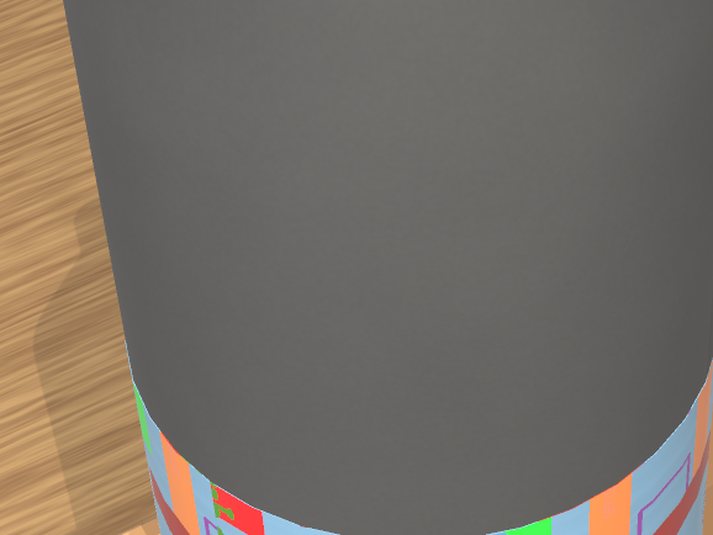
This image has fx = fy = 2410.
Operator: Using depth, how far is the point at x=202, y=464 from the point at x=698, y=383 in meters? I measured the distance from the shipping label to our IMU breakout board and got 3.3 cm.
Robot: 0.071
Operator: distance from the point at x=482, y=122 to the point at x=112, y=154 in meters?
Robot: 0.055
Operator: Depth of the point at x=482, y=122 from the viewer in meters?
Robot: 0.273
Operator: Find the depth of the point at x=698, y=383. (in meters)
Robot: 0.341
